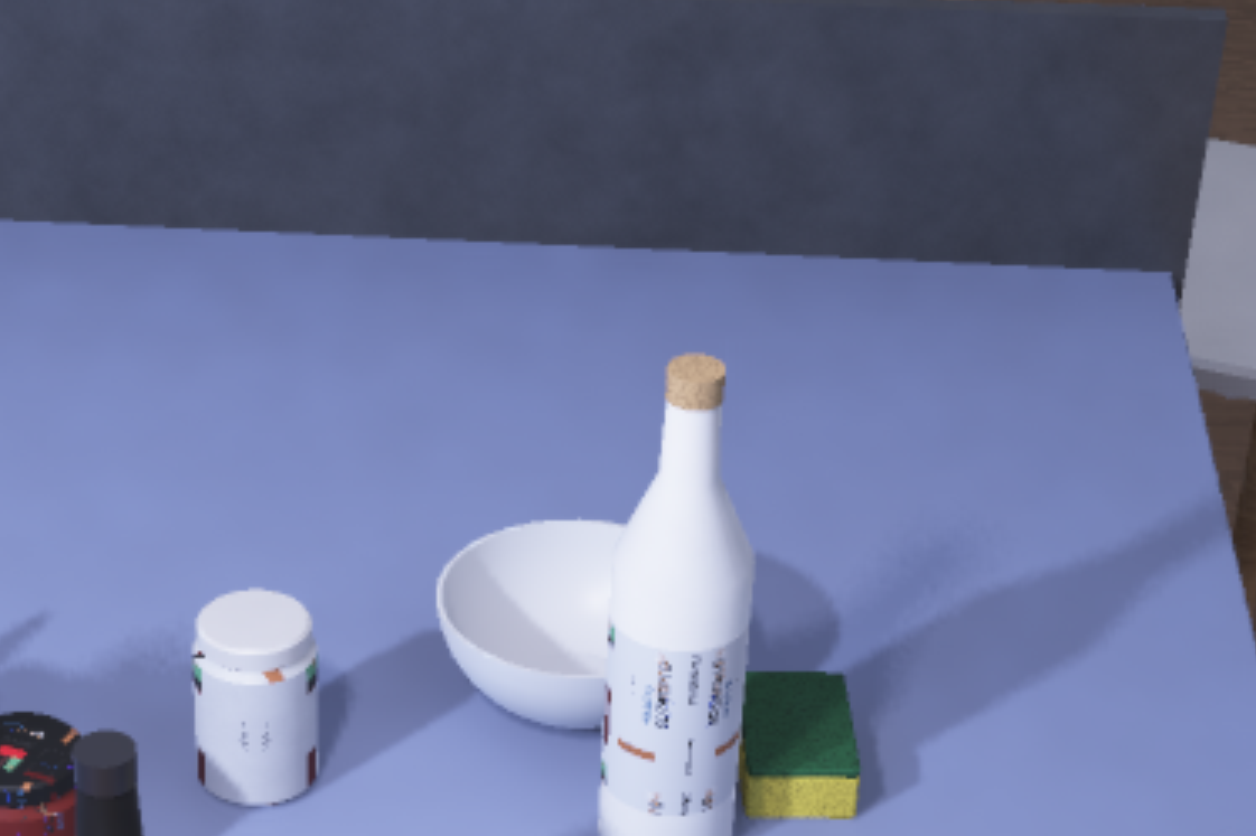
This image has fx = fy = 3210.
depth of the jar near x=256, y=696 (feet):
5.9
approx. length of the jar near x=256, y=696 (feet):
0.4
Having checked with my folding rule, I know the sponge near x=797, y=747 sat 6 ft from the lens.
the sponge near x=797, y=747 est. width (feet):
0.2
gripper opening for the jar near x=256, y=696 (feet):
0.2
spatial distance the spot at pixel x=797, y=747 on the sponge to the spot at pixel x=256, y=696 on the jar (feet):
1
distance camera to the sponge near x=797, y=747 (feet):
6
